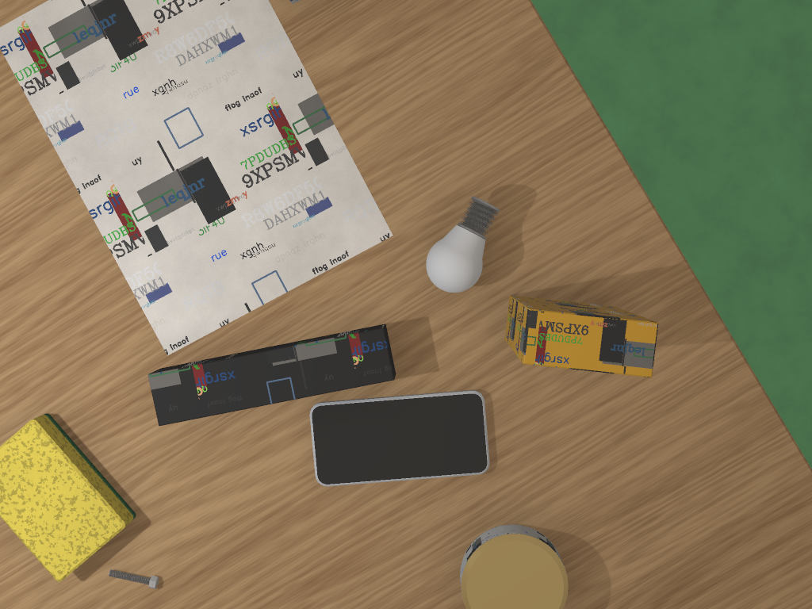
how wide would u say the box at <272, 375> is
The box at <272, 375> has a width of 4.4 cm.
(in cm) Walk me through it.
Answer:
Actual span ≈ 4.4 cm, as given
There's nothing to calculate: the width is 4.4 cm.
